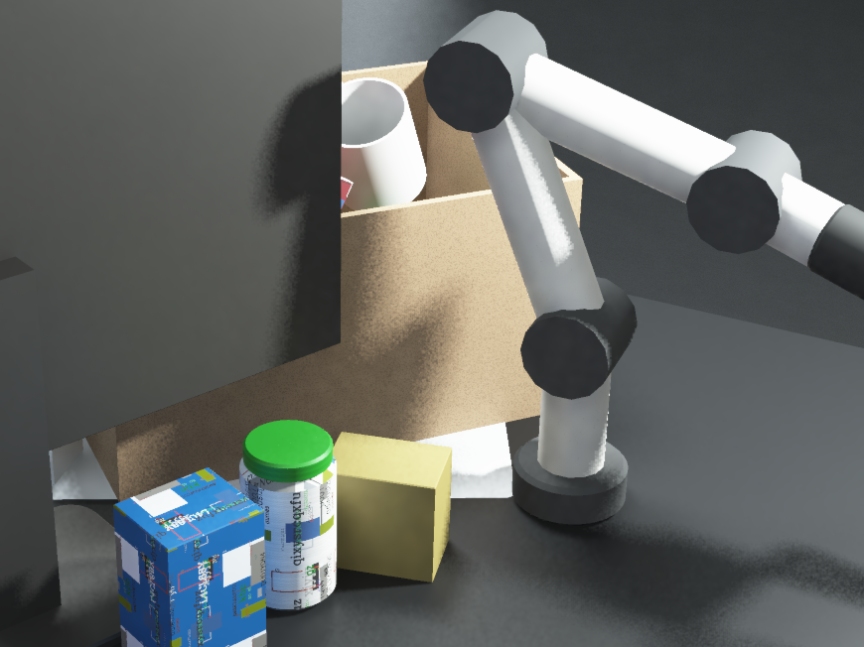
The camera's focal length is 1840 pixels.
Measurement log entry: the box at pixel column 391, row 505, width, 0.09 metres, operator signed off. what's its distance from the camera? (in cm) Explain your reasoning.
True size ≈ 9.0 cm (your figure)
Edges: (336, 500), (449, 516)
Size in pixels = √((449 - 336)² + (516 - 500)²) = 114 px
Depth = focal length · true size / size in pixels = 1840 · 9.0 / 114 = 145.3 cm
